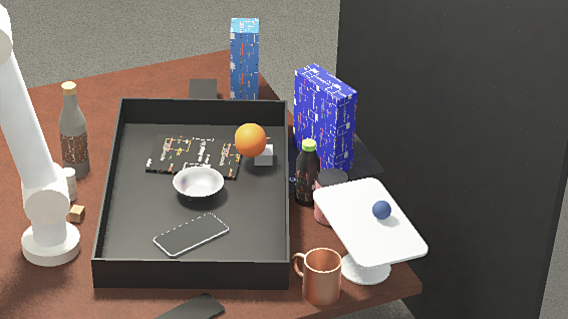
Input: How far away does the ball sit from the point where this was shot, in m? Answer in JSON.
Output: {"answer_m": 2.54}
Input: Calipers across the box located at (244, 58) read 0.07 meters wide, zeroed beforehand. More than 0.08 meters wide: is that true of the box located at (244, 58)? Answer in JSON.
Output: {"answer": false}
